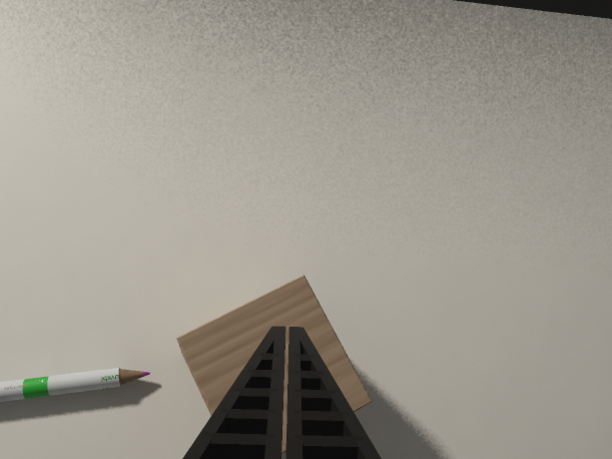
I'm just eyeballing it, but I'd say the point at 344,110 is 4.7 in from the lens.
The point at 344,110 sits 12.2 in from the camera.
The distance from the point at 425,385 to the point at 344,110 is 5.5 in.
